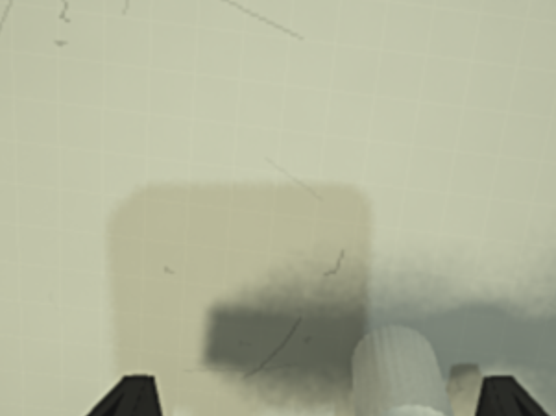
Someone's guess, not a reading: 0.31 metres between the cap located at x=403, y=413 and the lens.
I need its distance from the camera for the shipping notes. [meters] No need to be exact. Approximately 0.1 metres.
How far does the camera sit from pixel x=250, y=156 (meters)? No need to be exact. Approximately 0.12 metres.
